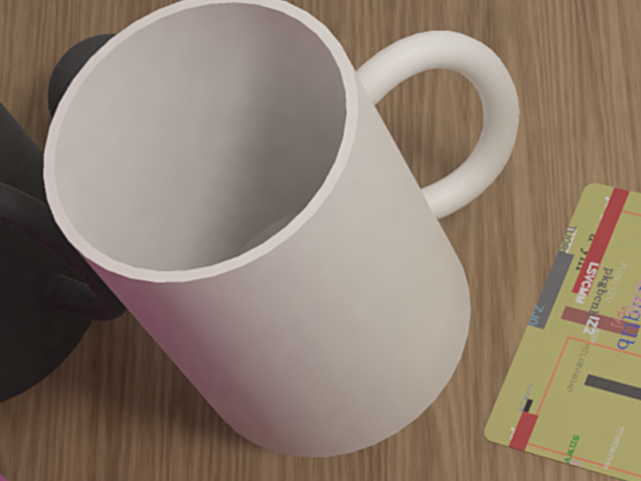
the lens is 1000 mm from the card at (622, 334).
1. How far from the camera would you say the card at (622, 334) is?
1000 mm
